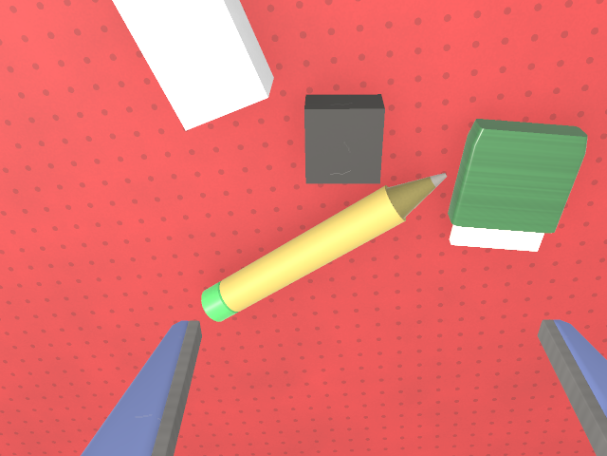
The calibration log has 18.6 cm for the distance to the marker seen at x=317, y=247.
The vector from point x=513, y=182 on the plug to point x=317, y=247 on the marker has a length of 6.9 cm.
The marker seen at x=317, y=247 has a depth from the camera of 18.6 cm.
